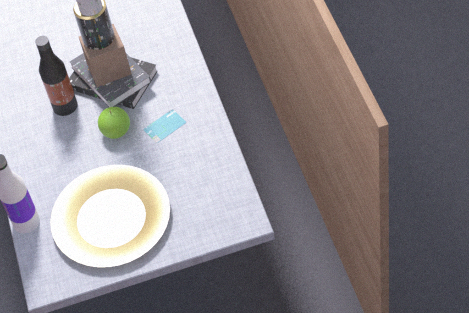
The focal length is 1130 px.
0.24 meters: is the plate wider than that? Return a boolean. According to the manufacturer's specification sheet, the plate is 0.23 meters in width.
False.
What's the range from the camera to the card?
About 2.29 meters.
